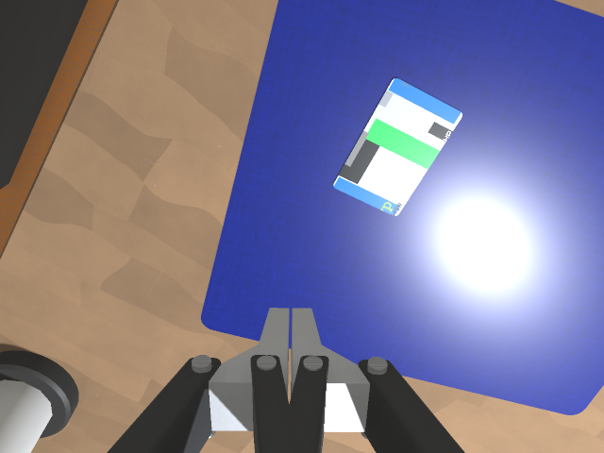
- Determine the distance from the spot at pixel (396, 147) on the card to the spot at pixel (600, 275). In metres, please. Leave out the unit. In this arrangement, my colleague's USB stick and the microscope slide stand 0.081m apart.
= 0.196
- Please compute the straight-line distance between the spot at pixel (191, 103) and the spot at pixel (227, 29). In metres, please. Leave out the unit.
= 0.054
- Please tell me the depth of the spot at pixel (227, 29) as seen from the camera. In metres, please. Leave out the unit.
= 0.309
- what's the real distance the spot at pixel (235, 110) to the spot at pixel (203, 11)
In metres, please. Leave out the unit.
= 0.063
